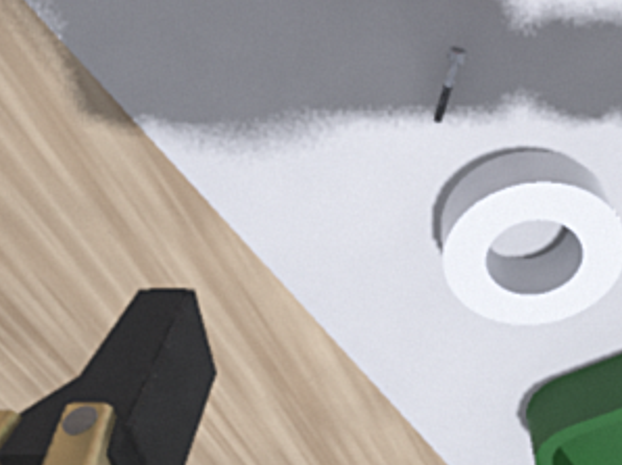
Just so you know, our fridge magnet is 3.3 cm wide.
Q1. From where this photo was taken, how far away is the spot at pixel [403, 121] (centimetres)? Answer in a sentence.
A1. The camera sees the spot at pixel [403, 121] at a depth of 19.5 cm.

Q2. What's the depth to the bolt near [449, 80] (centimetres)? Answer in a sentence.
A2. The camera sees the bolt near [449, 80] at a depth of 17.9 cm.

